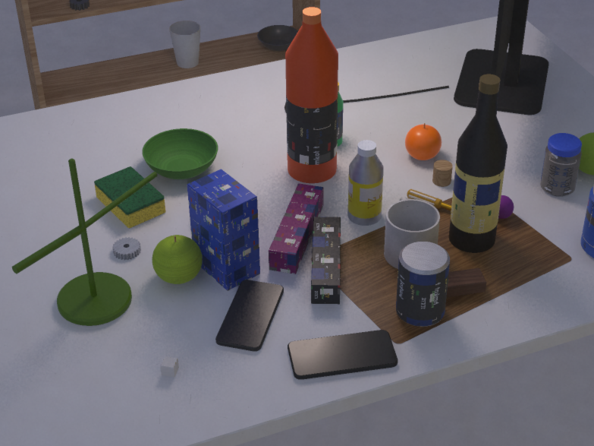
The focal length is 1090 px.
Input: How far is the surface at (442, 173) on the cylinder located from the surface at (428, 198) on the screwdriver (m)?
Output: 0.06 m.
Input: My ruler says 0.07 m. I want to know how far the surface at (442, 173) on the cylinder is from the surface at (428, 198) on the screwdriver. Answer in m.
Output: 0.07 m.
